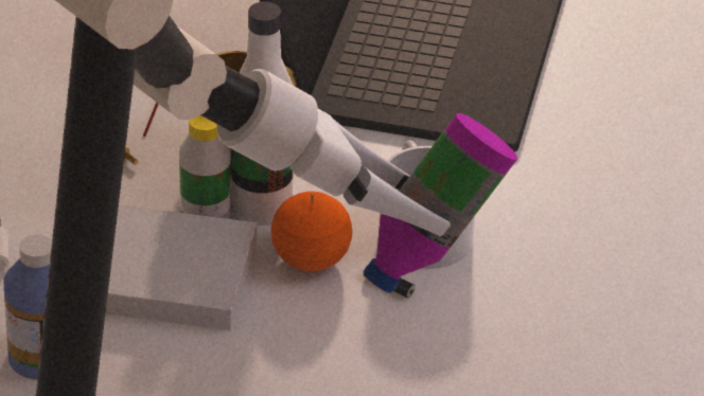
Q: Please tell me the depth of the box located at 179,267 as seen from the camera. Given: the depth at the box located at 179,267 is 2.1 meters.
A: The camera sees the box located at 179,267 at a depth of 2.1 meters.
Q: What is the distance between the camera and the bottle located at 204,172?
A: The bottle located at 204,172 is at a depth of 2.13 meters.
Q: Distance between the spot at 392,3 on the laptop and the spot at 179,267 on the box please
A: The Euclidean distance from the spot at 392,3 on the laptop to the spot at 179,267 on the box measures 0.42 meters.
